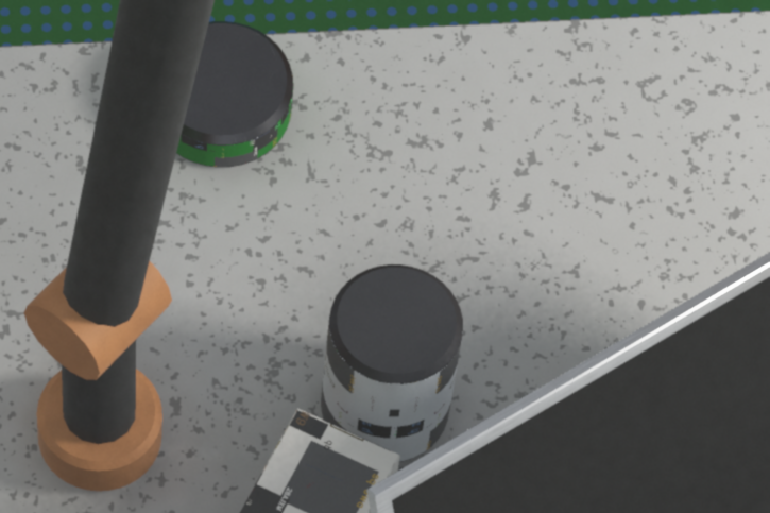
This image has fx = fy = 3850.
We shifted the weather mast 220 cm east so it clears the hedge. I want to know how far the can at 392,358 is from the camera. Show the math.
Physical span ≈ 10.6 cm
Edge pixels: (376, 443), (405, 266)
Span in the image = sqrt((405 - 376)^2 + (443 - 266)^2) = 179 px
Depth = focal length * physical span / span in the image = 3850 * 10.6 / 179 = 228.0 cm
